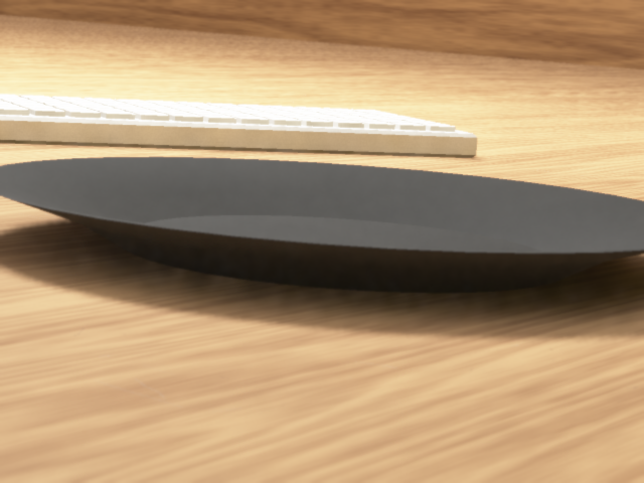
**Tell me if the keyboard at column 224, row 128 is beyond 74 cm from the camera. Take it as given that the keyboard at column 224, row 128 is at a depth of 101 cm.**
yes

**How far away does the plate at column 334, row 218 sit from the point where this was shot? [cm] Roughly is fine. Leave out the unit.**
71

